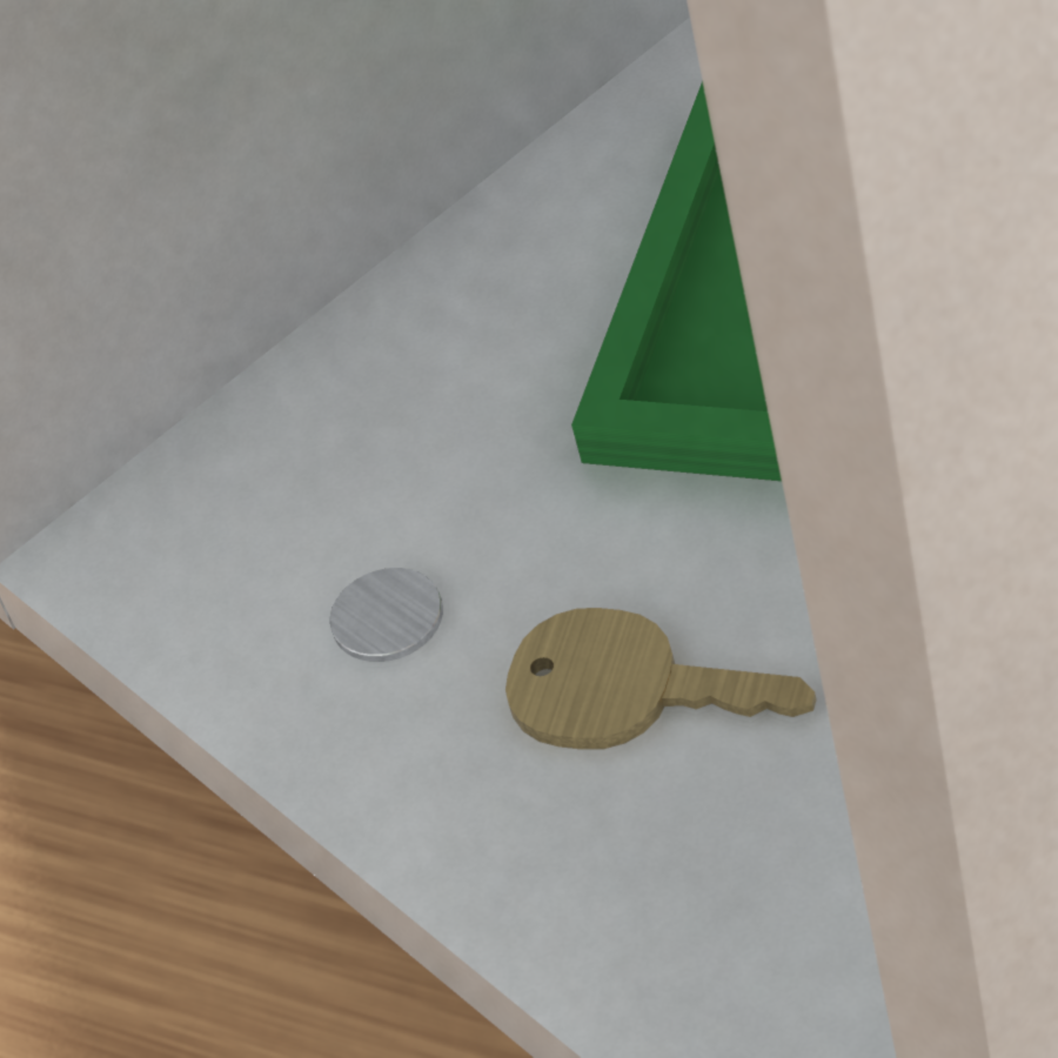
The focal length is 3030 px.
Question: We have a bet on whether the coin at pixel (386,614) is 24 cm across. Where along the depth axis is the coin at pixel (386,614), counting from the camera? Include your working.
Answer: Physical span ≈ 1.9 cm
Edges: (333, 632), (440, 596)
Span in pixels = √((440 − 333)² + (632 − 596)²) = 113 px
Distance from the camera = focal length × physical span ÷ span in pixels = 3030 × 1.9 ÷ 113 = 50.9 cm
